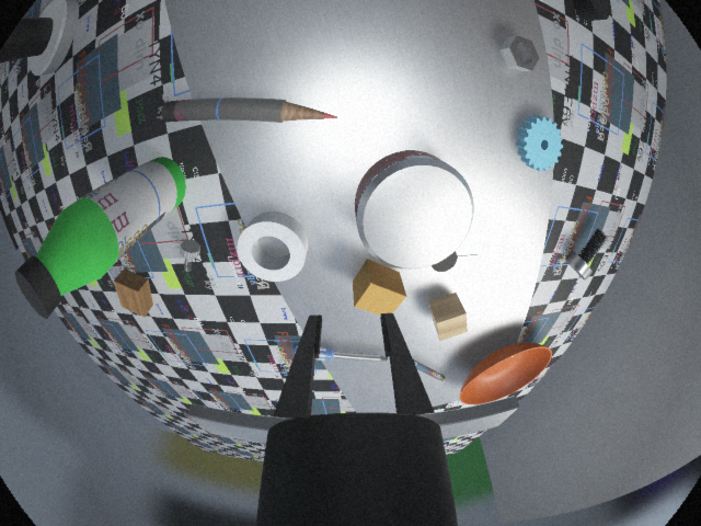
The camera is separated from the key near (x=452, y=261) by 22 cm.
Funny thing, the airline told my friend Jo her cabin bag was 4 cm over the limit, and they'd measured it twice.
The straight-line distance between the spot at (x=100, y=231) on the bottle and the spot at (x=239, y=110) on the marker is 11 cm.
